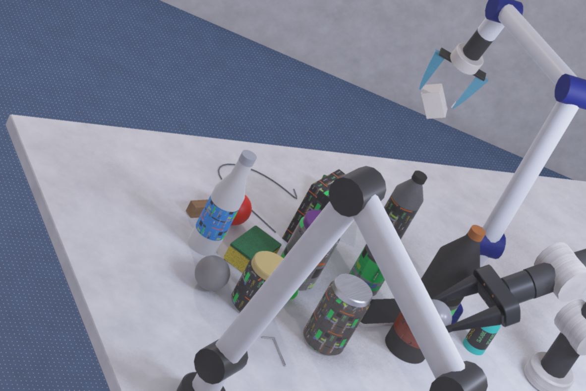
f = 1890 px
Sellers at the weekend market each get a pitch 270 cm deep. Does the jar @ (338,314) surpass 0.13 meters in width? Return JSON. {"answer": false}
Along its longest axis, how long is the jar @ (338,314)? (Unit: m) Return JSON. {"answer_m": 0.16}
